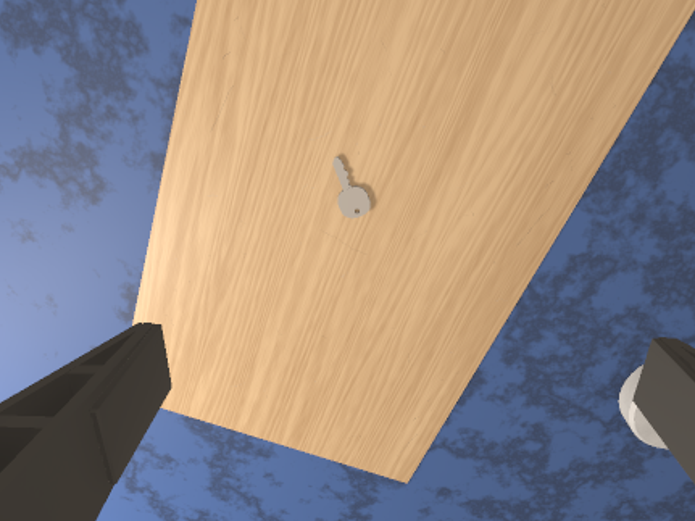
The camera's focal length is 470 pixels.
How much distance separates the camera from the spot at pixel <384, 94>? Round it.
Estimated at 31cm.

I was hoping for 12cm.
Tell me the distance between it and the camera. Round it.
The spot at pixel <384, 94> sits about 31cm away.

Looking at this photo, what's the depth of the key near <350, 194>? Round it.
About 34cm from the camera.

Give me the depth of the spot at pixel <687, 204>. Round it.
Looks like 33cm.

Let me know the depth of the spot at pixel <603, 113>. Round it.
Somewhere near 31cm.

